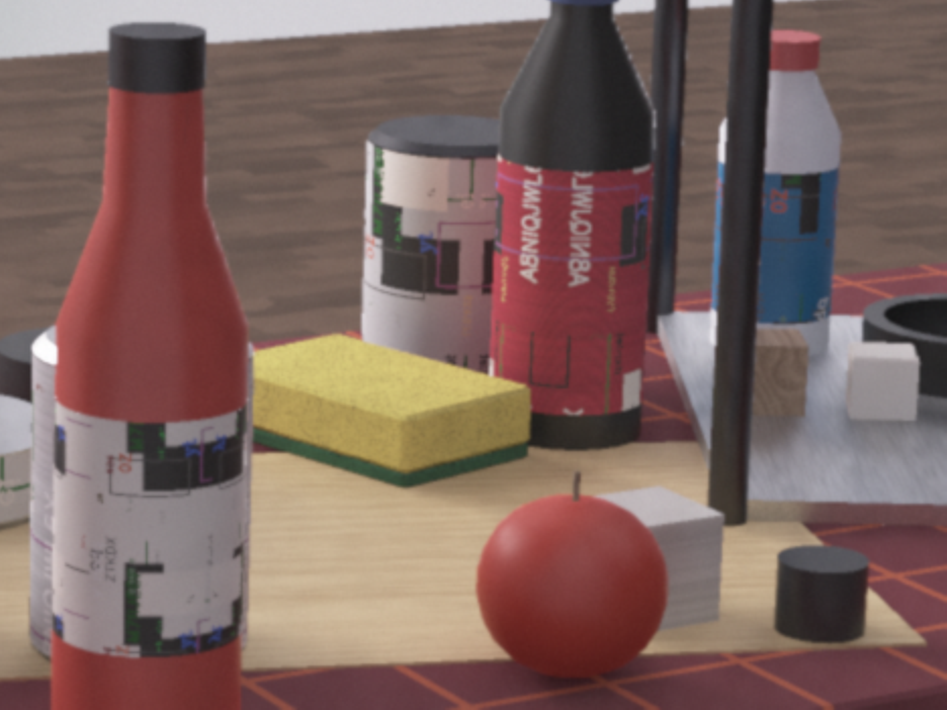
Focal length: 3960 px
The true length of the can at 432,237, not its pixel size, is 0.11 meters.
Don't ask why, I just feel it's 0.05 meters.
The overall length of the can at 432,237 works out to 0.11 meters.
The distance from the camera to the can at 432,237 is 1.66 meters.
